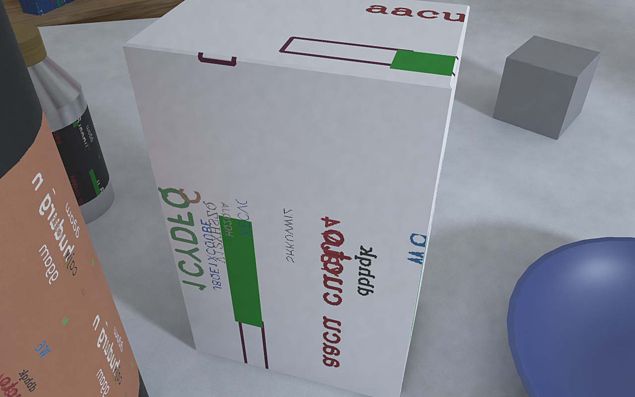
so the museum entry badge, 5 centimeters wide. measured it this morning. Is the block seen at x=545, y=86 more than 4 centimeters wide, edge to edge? yes
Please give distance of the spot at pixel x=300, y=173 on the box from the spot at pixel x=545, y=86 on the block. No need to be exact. 29 centimeters
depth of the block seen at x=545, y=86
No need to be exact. 39 centimeters
